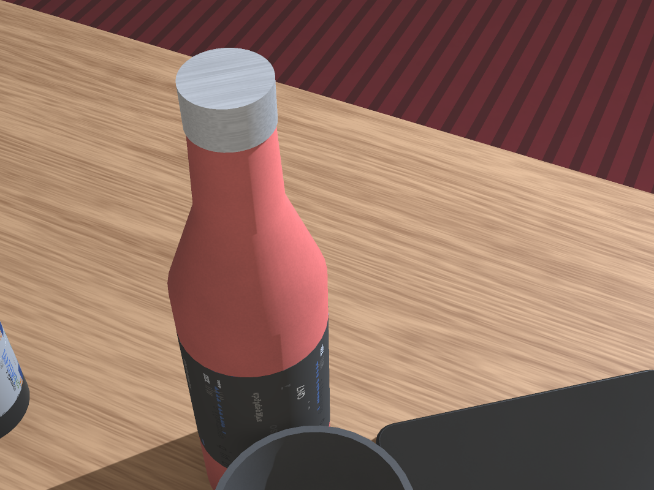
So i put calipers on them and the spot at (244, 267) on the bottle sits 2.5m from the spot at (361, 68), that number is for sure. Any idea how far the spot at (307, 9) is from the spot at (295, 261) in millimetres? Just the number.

2746

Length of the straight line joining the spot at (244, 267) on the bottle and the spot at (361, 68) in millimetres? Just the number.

2500

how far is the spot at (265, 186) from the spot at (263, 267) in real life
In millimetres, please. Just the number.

44

